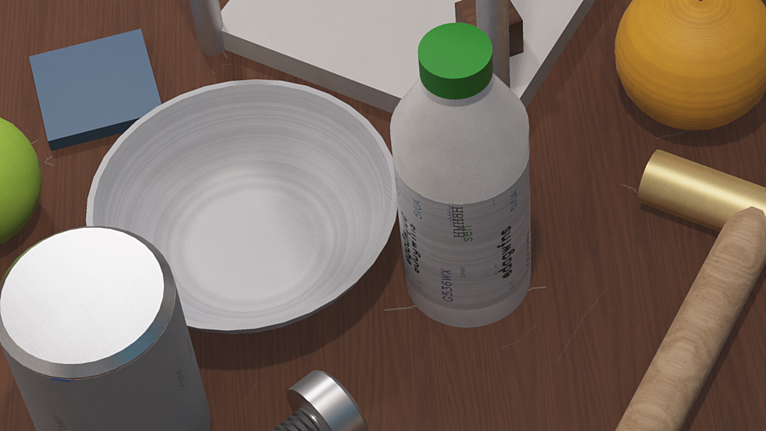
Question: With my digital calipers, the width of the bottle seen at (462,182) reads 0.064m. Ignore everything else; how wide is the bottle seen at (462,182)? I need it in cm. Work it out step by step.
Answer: Physical span = 6.4 cm (given)
There's nothing to calculate: the width is 6.4 cm.
